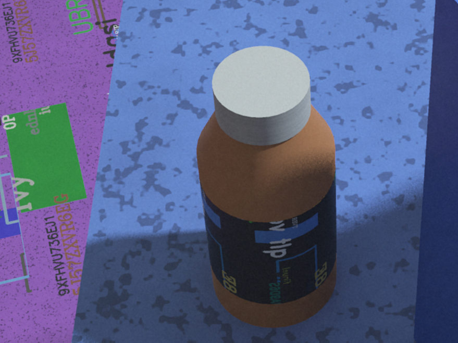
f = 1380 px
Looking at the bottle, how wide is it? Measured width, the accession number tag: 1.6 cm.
4.4 cm
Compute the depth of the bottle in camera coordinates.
43.2 cm
